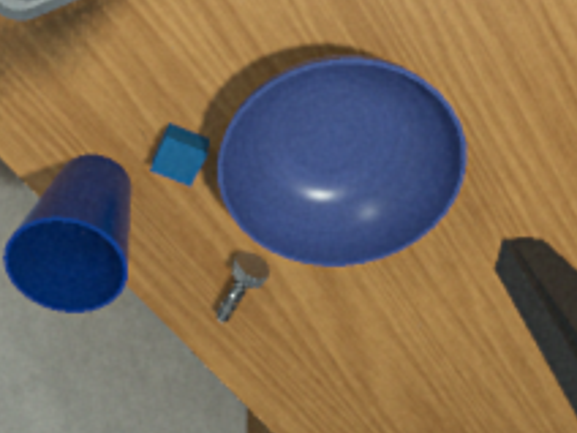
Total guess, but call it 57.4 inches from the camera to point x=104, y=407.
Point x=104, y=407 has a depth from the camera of 29.4 inches.
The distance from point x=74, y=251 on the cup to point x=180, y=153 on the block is 4.1 inches.
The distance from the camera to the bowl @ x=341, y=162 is 18 inches.
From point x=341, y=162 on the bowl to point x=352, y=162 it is 0.3 inches.
